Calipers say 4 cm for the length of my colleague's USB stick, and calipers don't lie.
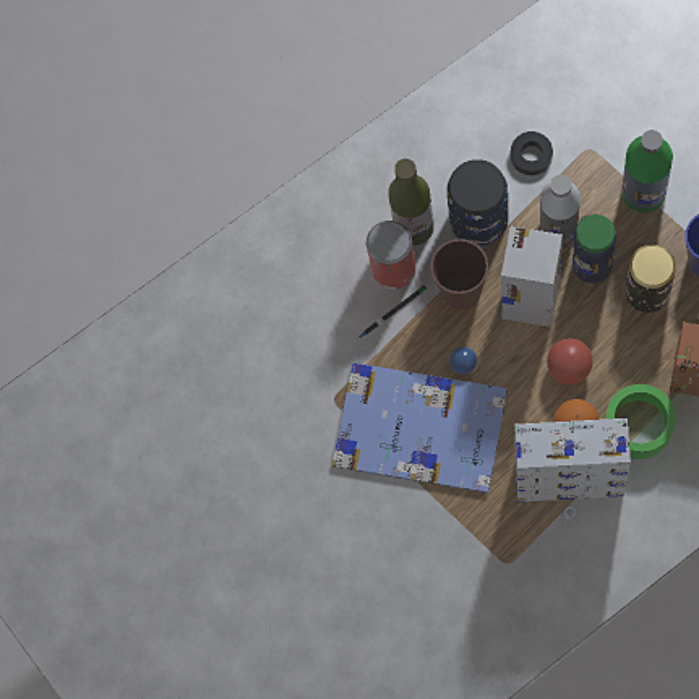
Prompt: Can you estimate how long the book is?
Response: 23 cm

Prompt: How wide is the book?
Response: 16 cm

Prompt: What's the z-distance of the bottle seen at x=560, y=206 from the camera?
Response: 289 cm

